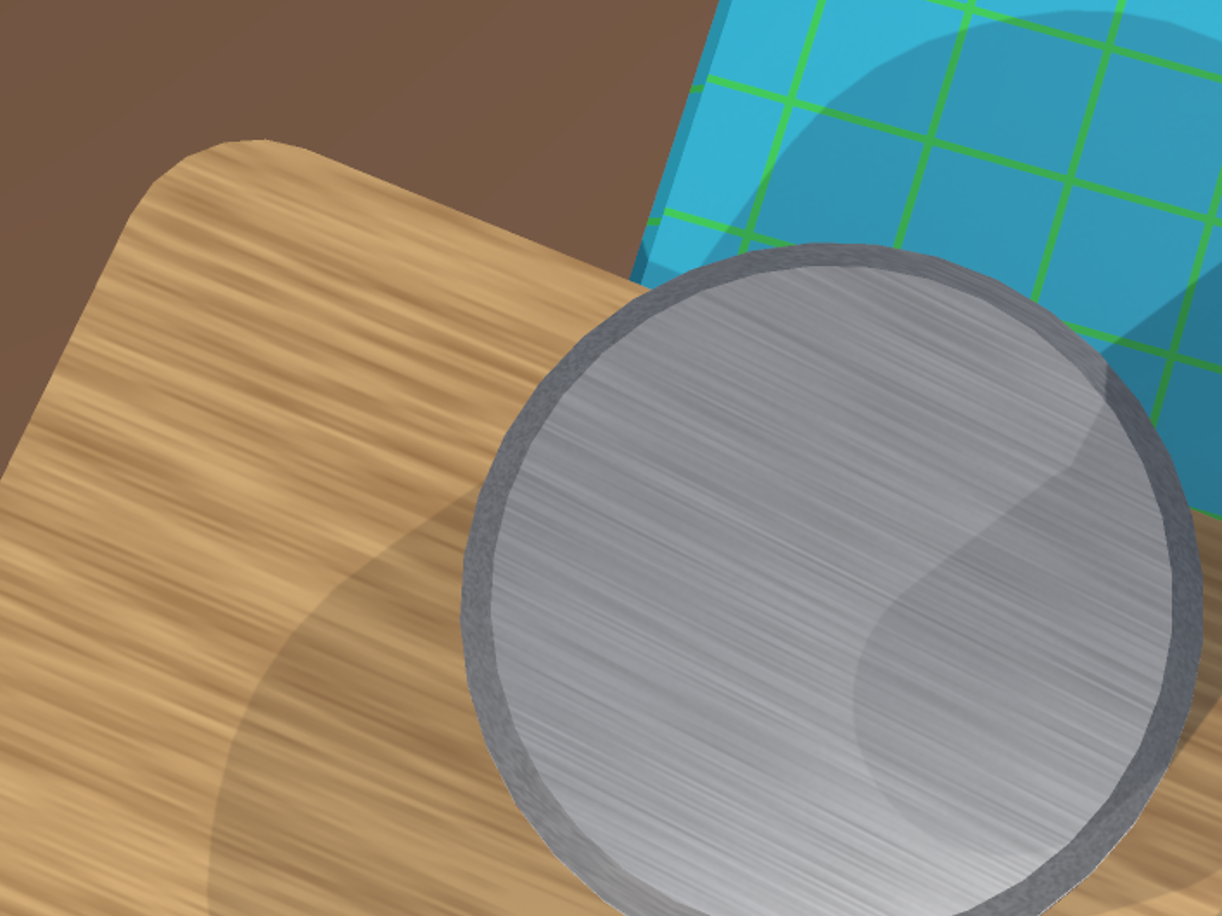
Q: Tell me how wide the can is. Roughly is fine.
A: 8 centimetres
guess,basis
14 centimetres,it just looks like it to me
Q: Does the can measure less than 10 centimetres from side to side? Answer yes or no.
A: Yes
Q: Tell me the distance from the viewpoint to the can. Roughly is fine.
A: 32 centimetres
